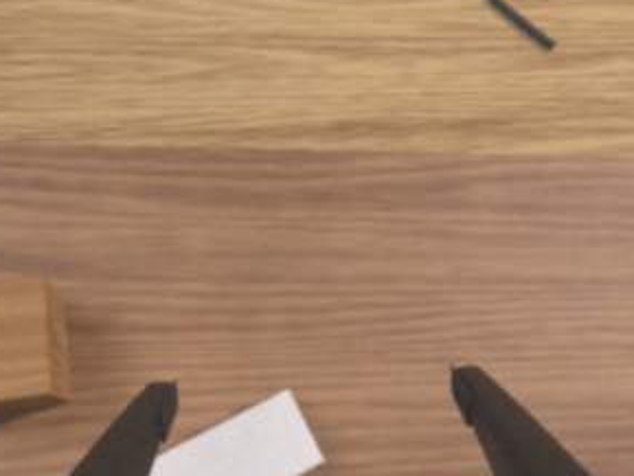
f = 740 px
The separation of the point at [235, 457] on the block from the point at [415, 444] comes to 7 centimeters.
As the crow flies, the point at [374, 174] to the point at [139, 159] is 9.3 centimeters.
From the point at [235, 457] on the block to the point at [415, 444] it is 7 centimeters.
